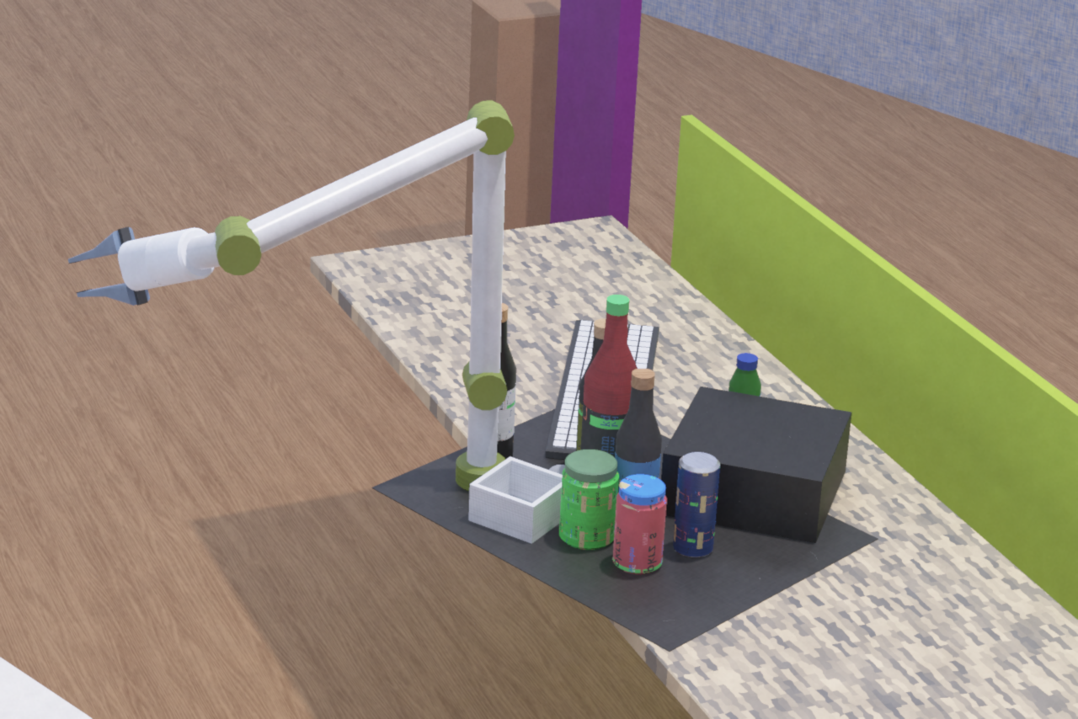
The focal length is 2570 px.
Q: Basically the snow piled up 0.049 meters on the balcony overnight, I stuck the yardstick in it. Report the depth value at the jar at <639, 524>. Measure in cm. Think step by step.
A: True size: about 12.9 cm
Opposite edges: (636, 574), (643, 474)
Size in the image = sqrt((643 - 636)^2 + (574 - 474)^2) = 100 px
Distance from the camera = focal length * true size / size in the image = 2570 * 12.9 / 100 = 331.5 cm
